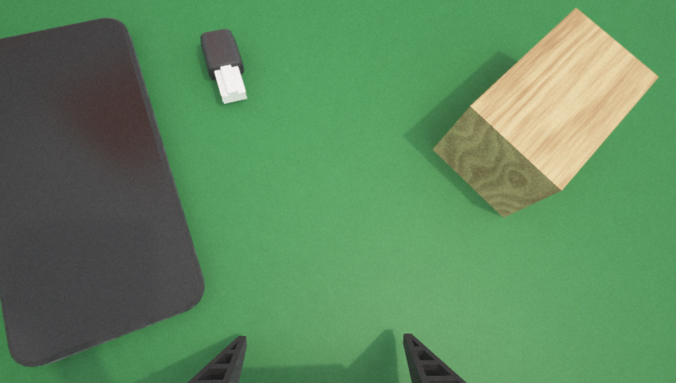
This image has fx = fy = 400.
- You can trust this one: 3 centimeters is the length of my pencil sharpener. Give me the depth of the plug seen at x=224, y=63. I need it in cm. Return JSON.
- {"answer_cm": 19}
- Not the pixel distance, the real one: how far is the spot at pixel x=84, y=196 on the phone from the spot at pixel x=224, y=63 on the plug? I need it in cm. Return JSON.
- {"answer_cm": 9}
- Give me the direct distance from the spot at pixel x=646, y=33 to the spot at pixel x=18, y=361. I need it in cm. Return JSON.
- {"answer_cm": 37}
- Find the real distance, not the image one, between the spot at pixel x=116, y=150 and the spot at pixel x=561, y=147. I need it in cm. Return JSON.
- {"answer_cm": 19}
